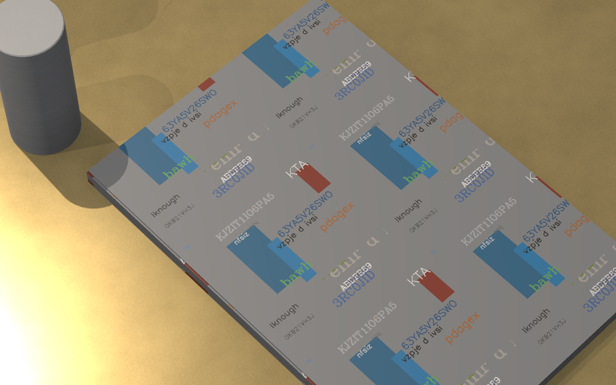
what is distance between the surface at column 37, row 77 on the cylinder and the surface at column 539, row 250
26.3 cm

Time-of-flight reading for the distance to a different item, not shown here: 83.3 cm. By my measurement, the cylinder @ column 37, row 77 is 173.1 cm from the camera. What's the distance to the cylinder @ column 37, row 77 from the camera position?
173.1 cm

